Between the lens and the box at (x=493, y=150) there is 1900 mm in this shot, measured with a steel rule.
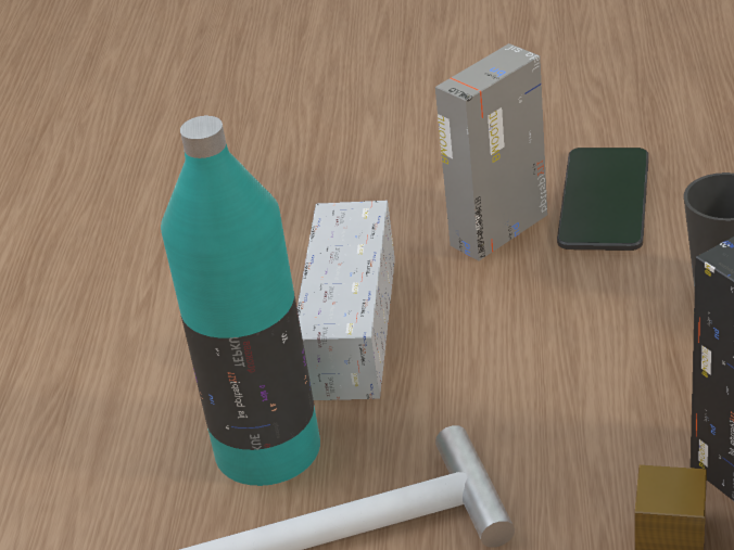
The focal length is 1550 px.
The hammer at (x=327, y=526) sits 1596 mm from the camera.
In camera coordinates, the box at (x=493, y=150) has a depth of 1900 mm.
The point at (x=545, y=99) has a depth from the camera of 2259 mm.
